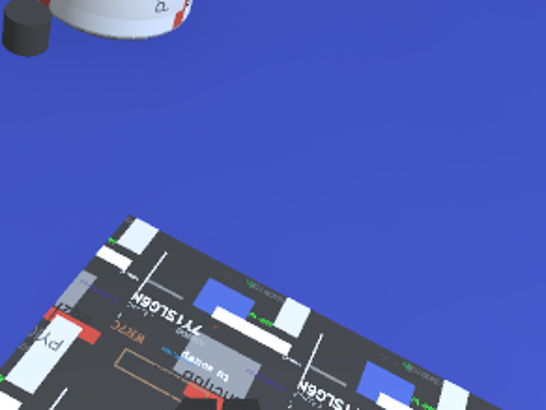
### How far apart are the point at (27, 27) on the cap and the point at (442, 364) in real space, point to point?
18.2cm

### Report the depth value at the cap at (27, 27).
27.8cm

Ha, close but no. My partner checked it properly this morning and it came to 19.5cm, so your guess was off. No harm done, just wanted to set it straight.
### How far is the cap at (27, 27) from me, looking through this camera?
19.5cm

